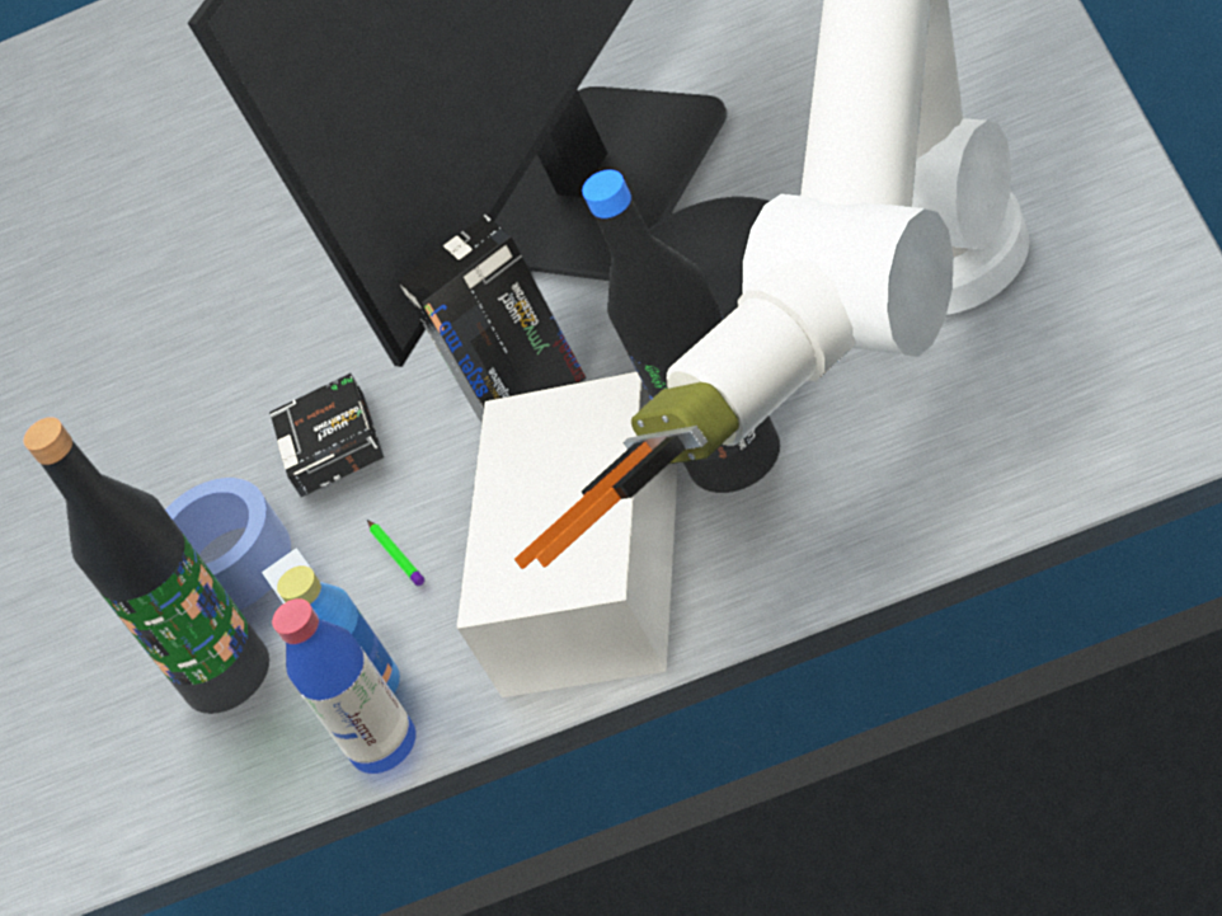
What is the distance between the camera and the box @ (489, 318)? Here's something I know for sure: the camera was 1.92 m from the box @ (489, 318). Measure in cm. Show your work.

Depth ≈ 192.0 cm, as given
There's nothing to calculate: the depth is 192.0 cm.
